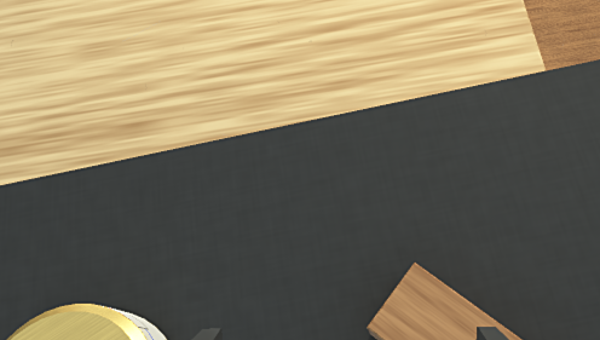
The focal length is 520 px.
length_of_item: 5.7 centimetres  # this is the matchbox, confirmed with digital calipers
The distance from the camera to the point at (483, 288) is 25.7 centimetres.
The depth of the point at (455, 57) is 31.2 centimetres.
